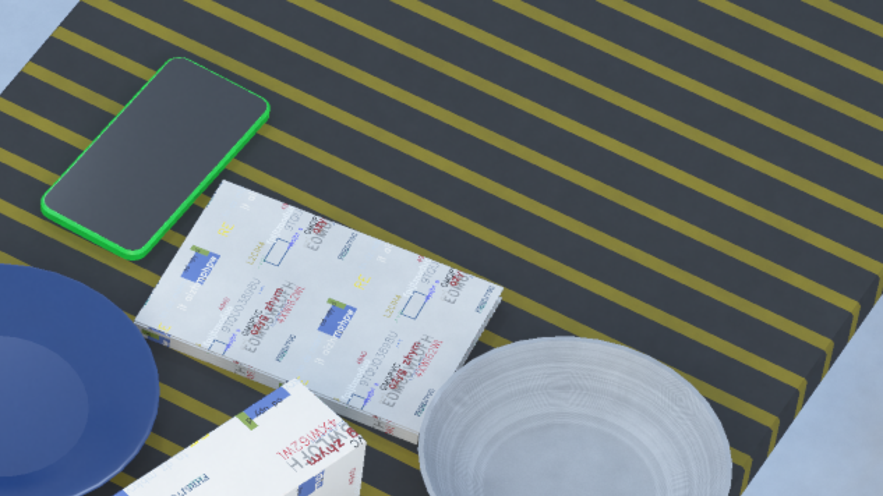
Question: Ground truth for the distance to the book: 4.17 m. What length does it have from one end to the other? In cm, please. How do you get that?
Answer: Depth = 417.0 cm (from the question)
Endpoints: (175, 254), (461, 366)
Apparent size = √((461 - 175)² + (366 - 254)²) = 307 px
Focal length ≈ 5890 px
Physical size = depth × apparent size / focal length = 417.0 × 307 / 5890 = 21.7 cm
